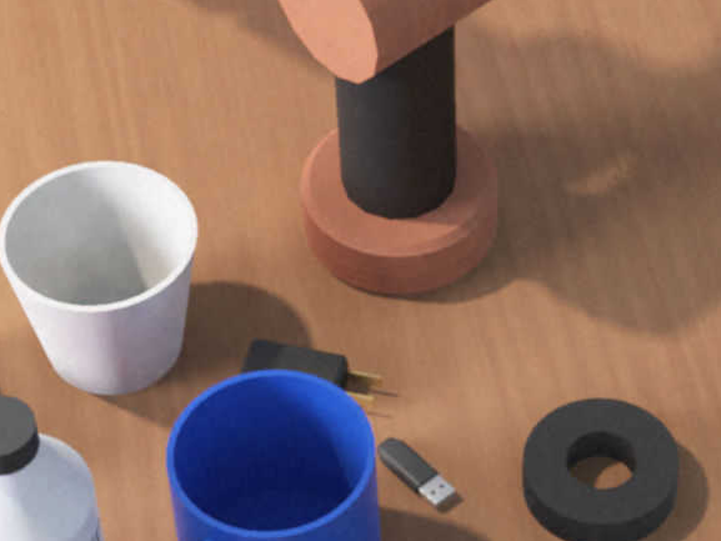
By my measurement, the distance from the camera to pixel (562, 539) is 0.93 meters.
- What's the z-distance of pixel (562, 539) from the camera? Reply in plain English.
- The z-distance from the camera to pixel (562, 539) is 0.93 meters.
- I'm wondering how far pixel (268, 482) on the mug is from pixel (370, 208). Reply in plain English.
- Going straight from pixel (268, 482) on the mug to pixel (370, 208) covers 0.11 meters.
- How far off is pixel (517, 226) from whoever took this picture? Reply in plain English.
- The camera sees pixel (517, 226) at a depth of 1.02 meters.
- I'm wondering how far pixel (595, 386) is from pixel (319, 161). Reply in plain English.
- The Euclidean distance from pixel (319, 161) to pixel (595, 386) measures 0.13 meters.
